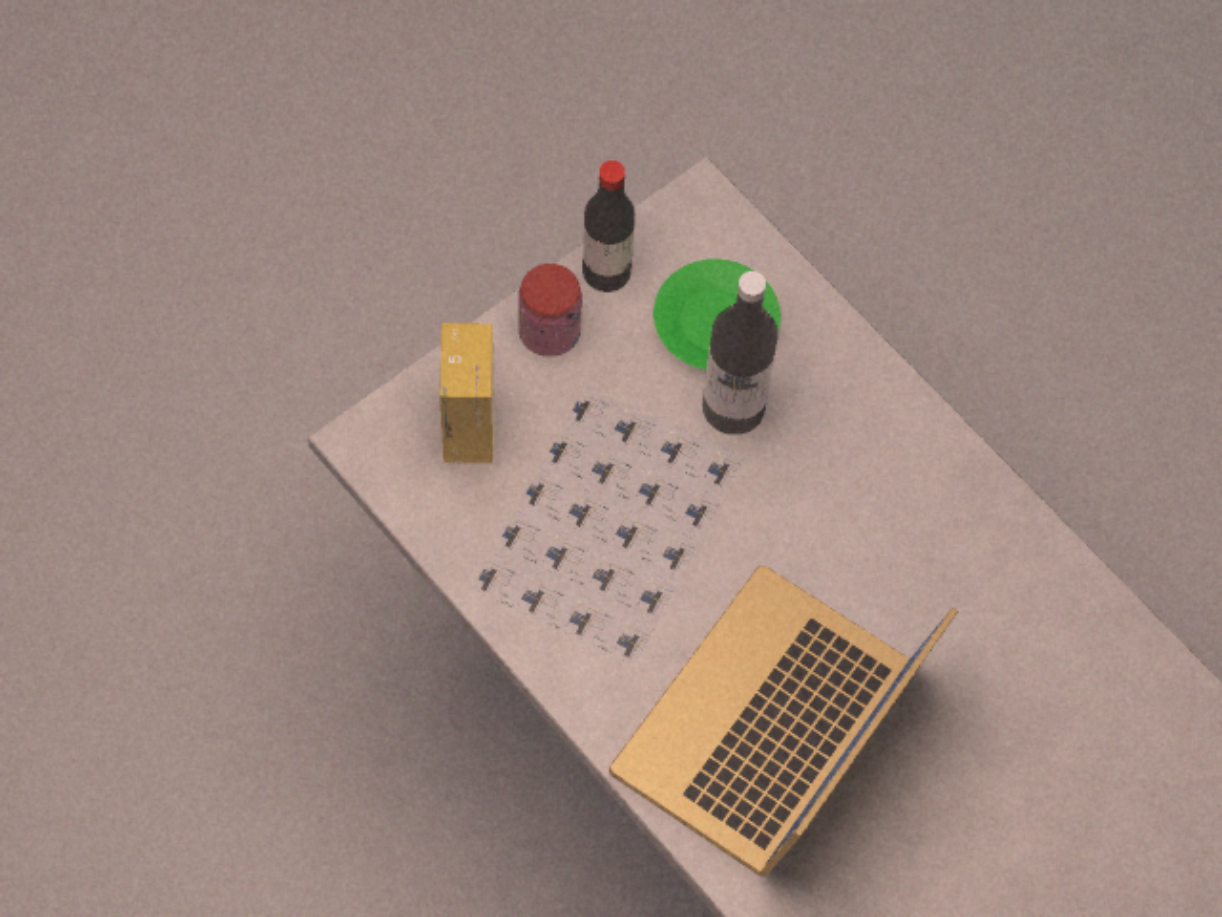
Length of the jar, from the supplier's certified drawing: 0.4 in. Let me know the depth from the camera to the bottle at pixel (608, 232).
Its depth is about 10.7 ft.
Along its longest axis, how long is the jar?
About 0.4 ft, going by the photo. Is 0.4 in a typo?
